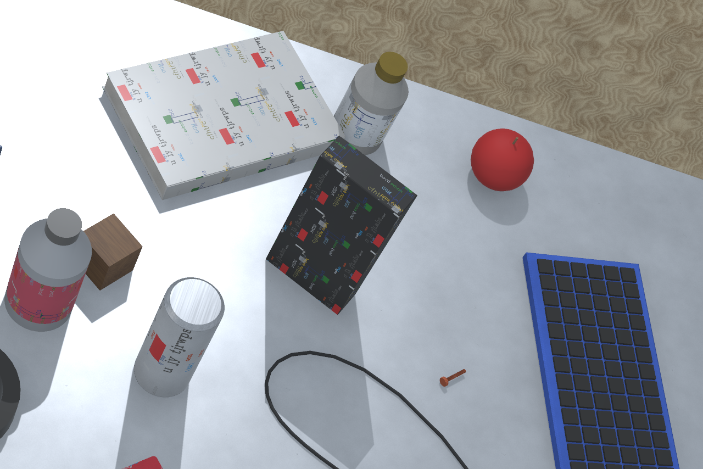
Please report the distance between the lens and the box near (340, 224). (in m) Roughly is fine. About 1.5 m
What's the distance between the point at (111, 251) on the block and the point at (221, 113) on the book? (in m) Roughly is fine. About 0.2 m
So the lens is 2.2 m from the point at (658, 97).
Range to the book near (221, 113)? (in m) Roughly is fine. About 1.7 m
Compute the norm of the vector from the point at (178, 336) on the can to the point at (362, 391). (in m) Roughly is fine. About 0.2 m
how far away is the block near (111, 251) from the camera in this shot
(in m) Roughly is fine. About 1.5 m
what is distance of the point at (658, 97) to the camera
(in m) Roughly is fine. 2.2 m
